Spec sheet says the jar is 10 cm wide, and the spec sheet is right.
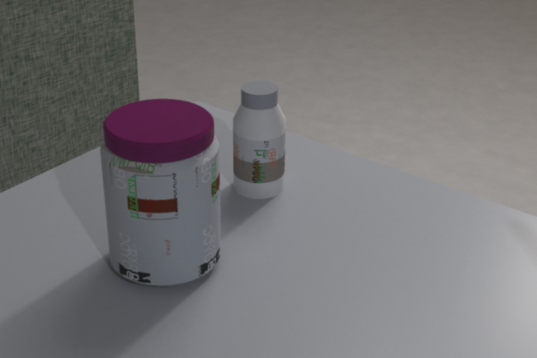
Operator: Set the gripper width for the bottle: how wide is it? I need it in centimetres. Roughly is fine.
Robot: ~5 cm
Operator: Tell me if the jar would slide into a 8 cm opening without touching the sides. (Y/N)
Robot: N
